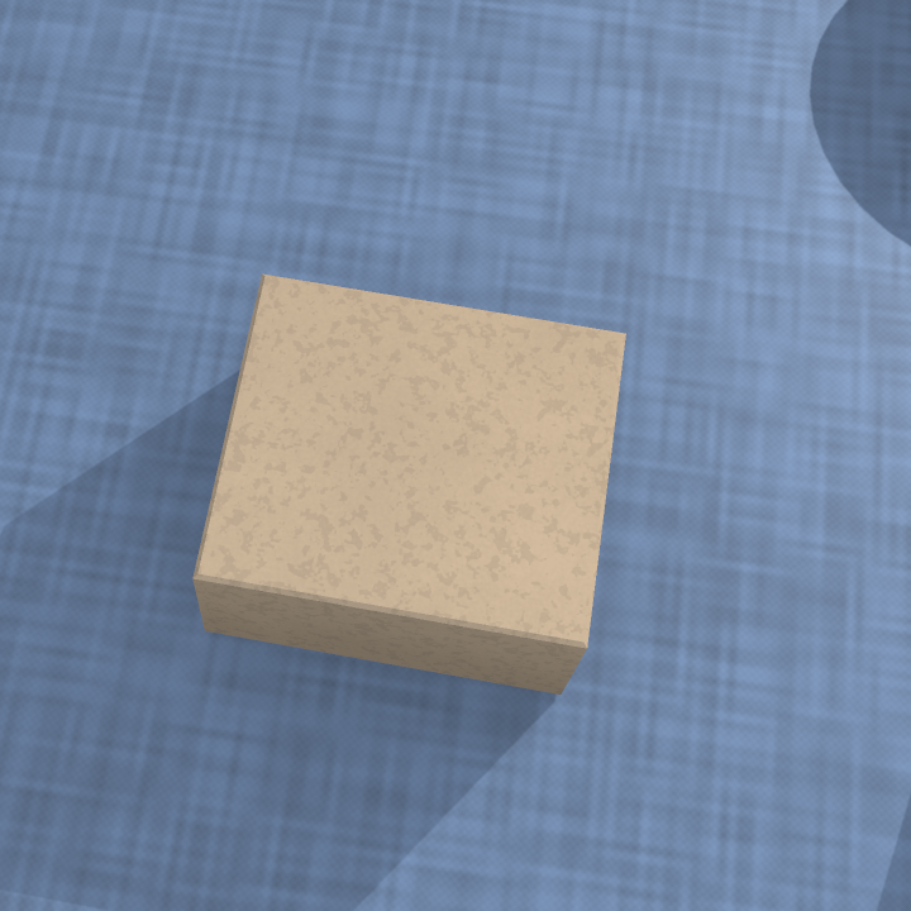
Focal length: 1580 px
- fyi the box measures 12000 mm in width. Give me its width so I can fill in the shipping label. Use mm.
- 12000 mm can't be right. It looks like about 69 mm.
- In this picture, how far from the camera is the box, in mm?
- Approximately 283 mm
